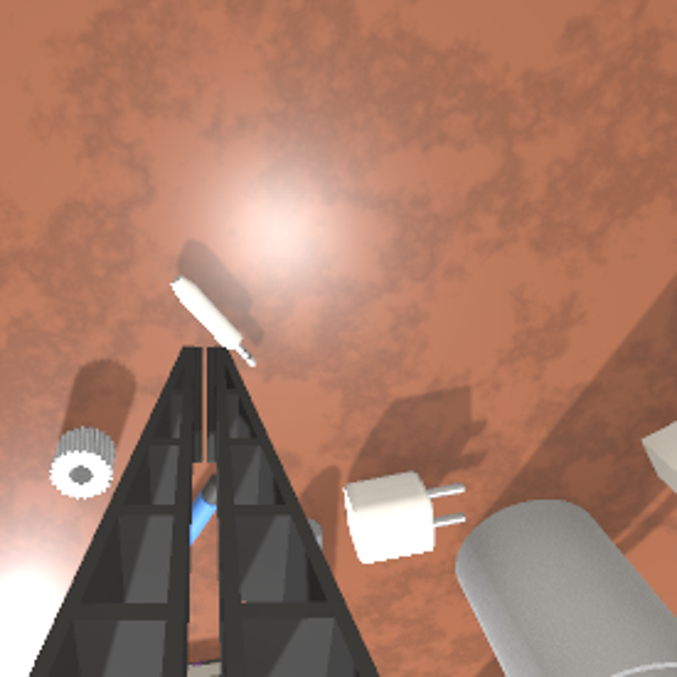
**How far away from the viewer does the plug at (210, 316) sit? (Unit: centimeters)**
That's 23 cm.

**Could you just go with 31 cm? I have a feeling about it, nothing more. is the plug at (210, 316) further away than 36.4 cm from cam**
no

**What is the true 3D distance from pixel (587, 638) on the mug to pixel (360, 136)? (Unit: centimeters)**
I get 22.2 cm.

